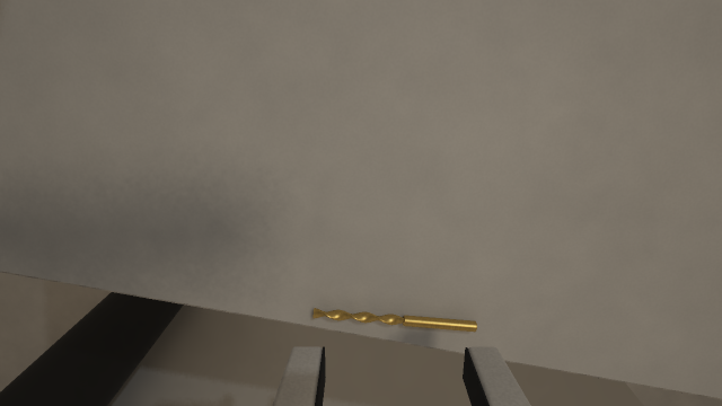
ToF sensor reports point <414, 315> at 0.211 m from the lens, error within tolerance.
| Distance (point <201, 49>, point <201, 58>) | 0.004 m |
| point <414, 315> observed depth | 0.211 m |
